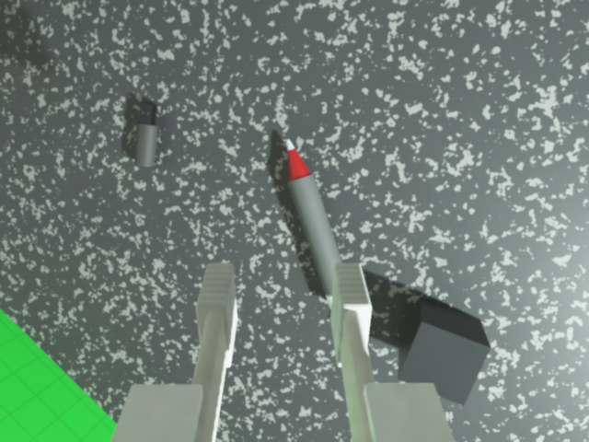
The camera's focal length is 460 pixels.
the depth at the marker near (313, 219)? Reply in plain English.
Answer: Maybe 0.253 metres.
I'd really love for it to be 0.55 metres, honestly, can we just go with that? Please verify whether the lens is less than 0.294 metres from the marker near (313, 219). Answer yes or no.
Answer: yes
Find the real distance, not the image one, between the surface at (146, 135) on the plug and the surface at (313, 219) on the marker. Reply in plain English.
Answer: Looks like 0.112 metres.
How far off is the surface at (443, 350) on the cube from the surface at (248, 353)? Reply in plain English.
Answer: Straight line: 0.126 metres.
